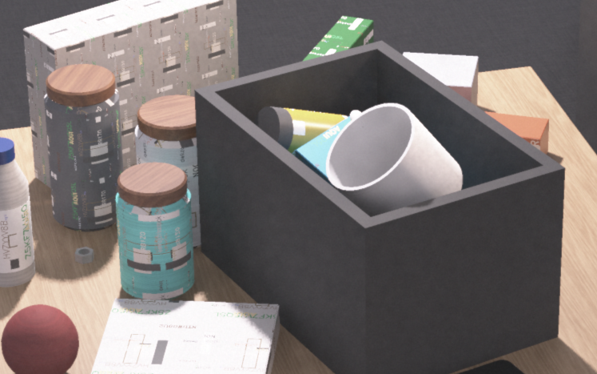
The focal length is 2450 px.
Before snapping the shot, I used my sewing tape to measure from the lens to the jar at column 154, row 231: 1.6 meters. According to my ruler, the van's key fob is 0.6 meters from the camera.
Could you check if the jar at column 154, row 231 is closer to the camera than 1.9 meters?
Yes
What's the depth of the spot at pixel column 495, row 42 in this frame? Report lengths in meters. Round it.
Roughly 3.1 meters
